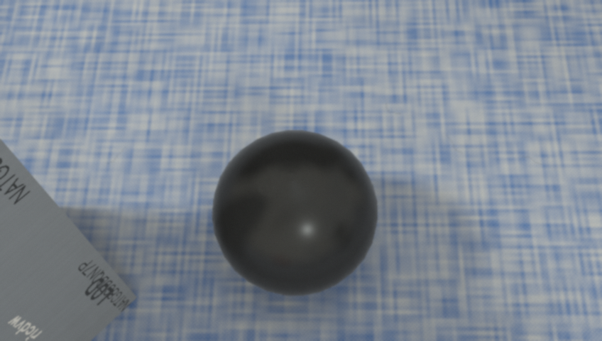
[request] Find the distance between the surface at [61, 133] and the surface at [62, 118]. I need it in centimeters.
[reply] 0.8 centimetres.
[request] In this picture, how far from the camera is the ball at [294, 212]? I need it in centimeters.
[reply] 26.3 centimetres.
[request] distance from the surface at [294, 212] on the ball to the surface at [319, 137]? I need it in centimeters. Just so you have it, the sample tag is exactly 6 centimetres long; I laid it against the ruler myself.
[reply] 3.7 centimetres.
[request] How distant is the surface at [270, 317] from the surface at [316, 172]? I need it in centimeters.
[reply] 7.8 centimetres.
